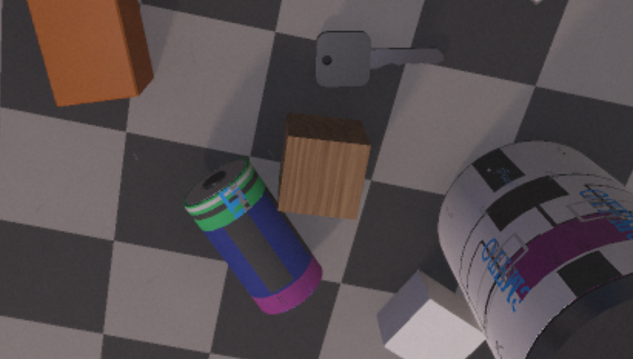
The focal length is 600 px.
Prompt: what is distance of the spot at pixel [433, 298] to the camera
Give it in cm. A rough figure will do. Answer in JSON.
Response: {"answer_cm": 27}

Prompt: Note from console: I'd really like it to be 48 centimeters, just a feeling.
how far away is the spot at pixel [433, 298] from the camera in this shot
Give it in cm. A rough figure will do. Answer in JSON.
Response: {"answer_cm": 27}

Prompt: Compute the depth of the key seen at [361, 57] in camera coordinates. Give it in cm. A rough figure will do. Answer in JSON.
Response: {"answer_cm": 24}

